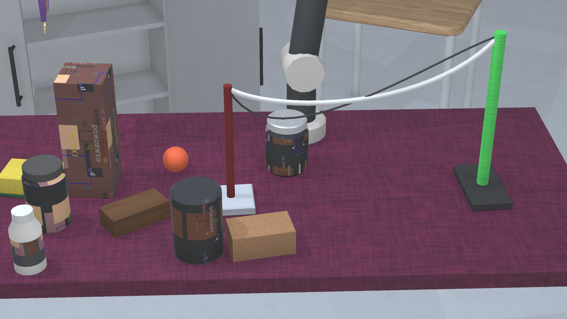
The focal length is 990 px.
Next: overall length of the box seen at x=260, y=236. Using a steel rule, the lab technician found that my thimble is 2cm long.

10cm

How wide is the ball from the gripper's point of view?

4cm

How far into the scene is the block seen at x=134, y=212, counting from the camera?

149cm

